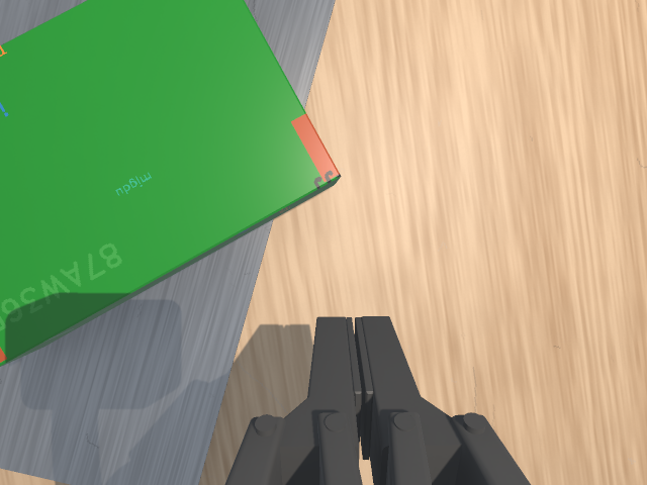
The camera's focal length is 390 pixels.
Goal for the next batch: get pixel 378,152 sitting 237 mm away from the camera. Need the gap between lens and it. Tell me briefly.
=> 204 mm from the camera.
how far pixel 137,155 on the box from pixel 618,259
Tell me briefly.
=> 247 mm
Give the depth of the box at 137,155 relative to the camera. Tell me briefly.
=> The camera is 162 mm from the box at 137,155.
